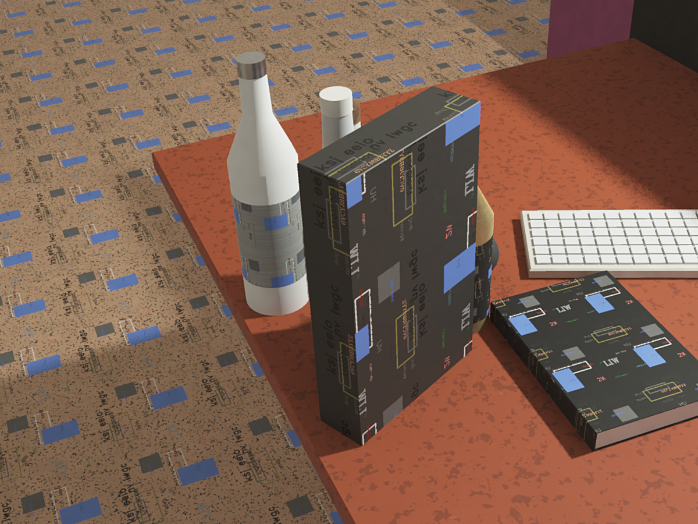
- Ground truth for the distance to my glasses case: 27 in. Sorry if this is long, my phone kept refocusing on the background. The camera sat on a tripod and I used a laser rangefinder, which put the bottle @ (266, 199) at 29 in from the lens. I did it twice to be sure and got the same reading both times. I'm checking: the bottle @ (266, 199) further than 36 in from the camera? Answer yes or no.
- No.
